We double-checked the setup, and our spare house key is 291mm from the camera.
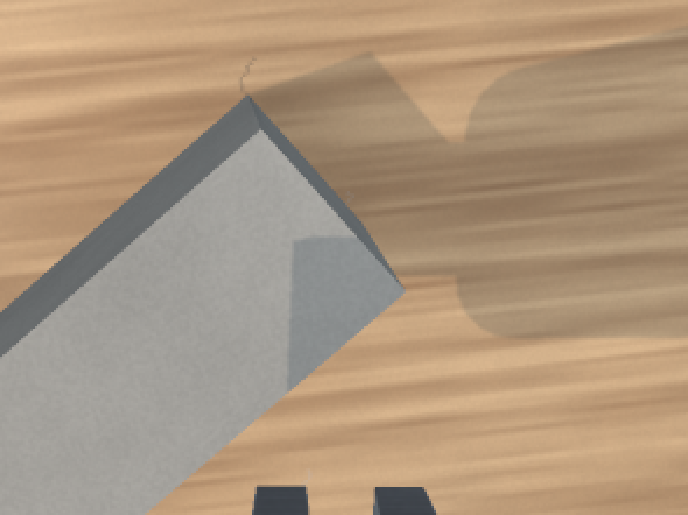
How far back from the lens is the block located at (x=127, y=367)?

154mm

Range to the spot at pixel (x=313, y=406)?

205mm

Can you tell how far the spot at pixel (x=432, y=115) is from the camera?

193mm

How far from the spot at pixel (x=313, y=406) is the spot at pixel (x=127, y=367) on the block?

59mm

